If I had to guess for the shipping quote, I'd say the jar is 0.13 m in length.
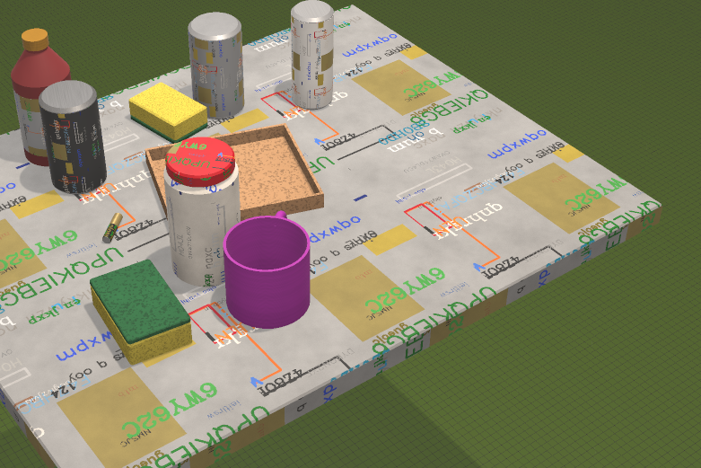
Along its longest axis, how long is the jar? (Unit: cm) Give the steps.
Depth ~ 129.3 cm
Edges: (199, 137), (206, 285)
Apparent size = sqrt((206 - 199)**2 + (285 - 137)**2) = 148 px
Focal length ~ 1230 px
True size = depth * apparent size / focal length = 129.3 * 148 / 1230 = 15.6 cm
